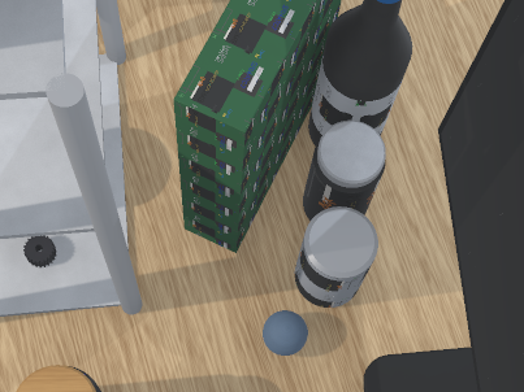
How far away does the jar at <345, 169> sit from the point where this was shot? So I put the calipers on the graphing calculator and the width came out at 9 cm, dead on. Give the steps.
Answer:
Real size ~ 6.3 cm
Endpoints: (310, 164), (379, 181)
Size in pixels = sqrt((379 - 310)**2 + (181 - 164)**2) = 71 px
Focal length ~ 1050 px
Depth = focal length * real size / size in pixels = 1050 * 6.3 / 71 = 93.2 cm
